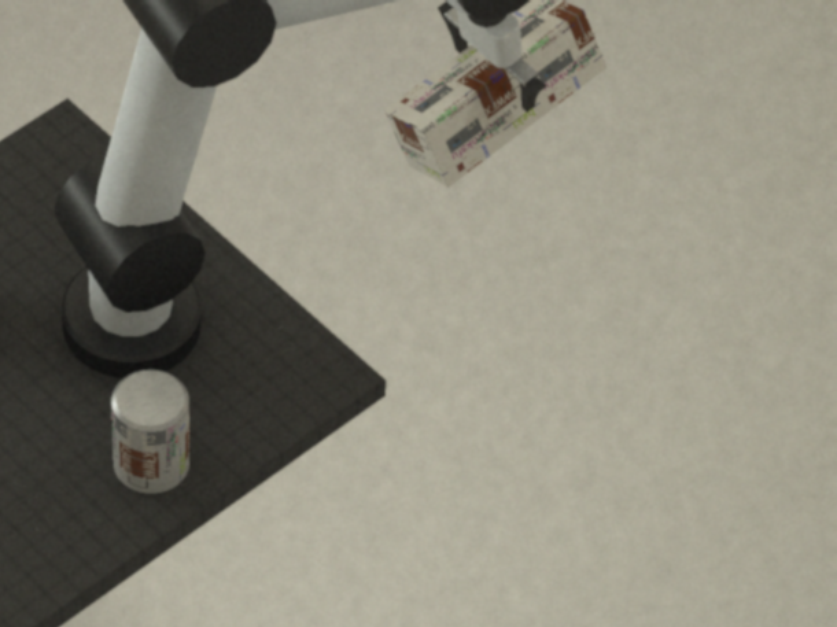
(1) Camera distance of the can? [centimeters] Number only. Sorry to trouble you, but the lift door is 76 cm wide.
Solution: 329
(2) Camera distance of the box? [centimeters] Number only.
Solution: 345
